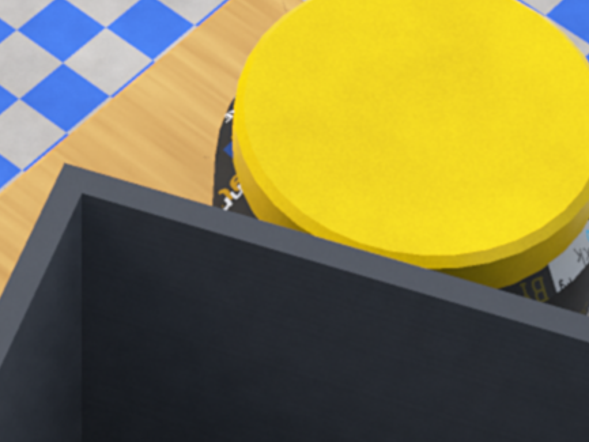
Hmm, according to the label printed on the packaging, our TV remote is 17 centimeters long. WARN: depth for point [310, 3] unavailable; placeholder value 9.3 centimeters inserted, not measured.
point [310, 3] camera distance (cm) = 69.2
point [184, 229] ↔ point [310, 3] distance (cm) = 7.9
